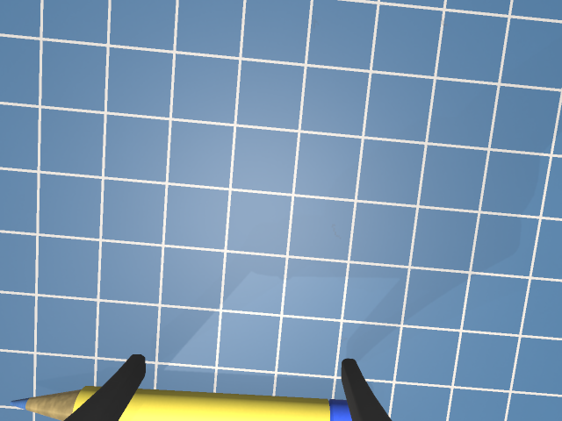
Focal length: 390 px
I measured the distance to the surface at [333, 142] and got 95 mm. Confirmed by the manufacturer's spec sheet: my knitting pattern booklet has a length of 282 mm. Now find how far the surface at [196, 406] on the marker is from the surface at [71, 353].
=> 36 mm
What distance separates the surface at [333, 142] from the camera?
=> 95 mm
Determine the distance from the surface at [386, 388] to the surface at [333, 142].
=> 66 mm
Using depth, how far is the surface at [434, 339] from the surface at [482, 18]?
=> 80 mm
